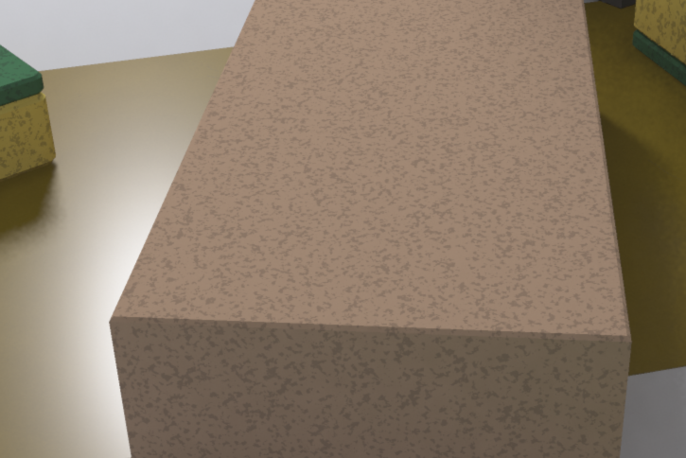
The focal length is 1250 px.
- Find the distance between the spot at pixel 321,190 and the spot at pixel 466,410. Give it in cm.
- Around 6.4 cm, point to point.
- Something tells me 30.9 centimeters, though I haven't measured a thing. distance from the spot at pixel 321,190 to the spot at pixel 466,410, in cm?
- Somewhere around 6.4 cm.
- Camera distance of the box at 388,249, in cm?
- Depth: 25.7 cm.
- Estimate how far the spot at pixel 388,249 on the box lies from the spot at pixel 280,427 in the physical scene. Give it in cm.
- It comes to 4.2 cm.
